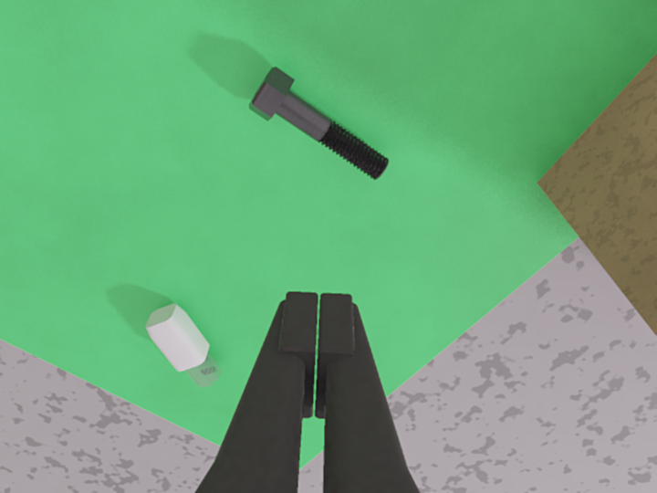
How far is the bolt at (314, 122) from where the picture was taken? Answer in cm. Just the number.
18.5

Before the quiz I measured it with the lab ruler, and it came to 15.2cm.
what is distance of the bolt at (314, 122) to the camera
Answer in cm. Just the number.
15.2

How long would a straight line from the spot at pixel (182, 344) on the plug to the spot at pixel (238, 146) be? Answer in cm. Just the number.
7.7

